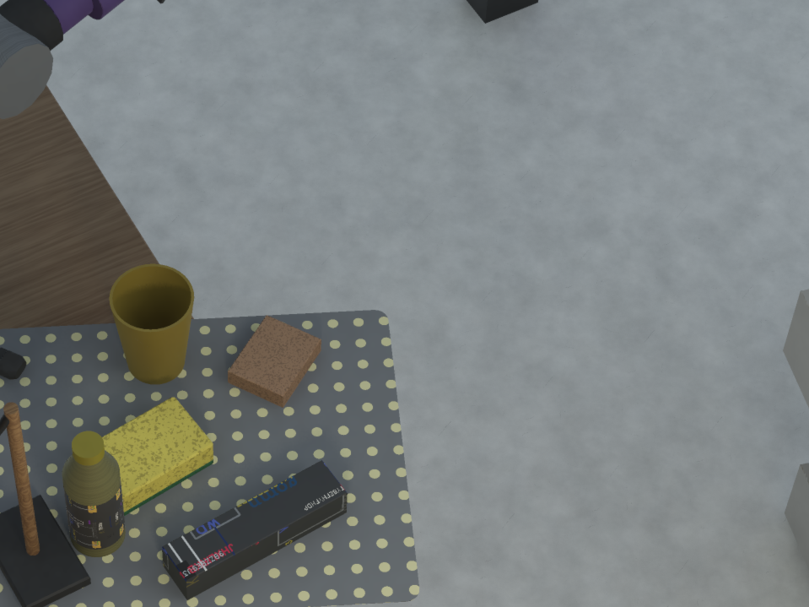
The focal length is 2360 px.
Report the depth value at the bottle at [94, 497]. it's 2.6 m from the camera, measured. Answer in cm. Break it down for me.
Distance from the camera ~ 260.0 cm (given)
No estimate is needed, so the answer is 260.0 cm.
